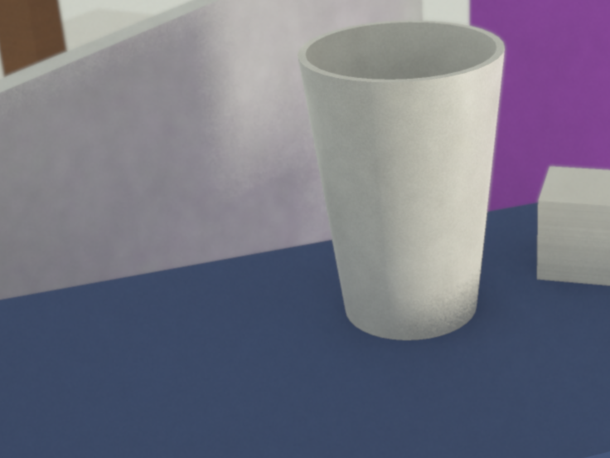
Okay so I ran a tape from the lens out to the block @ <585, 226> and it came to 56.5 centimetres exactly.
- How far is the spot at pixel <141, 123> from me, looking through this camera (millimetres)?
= 978
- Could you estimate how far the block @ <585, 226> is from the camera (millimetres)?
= 565
